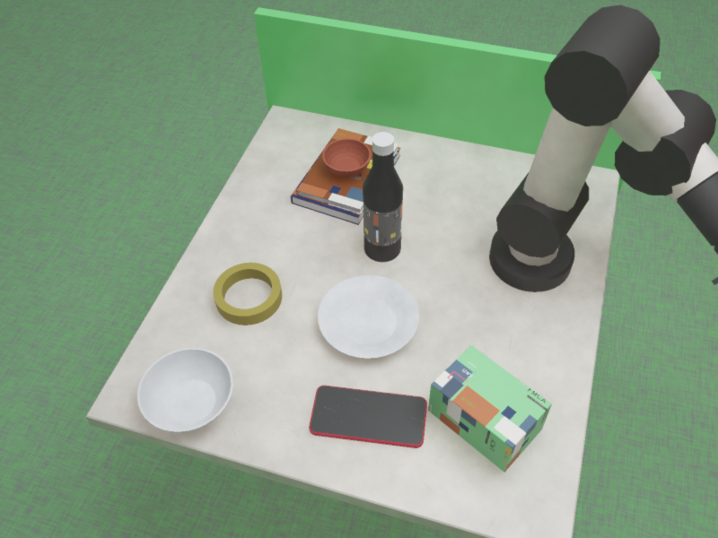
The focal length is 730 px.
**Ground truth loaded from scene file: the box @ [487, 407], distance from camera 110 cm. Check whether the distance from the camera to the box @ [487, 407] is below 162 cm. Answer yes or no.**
Yes

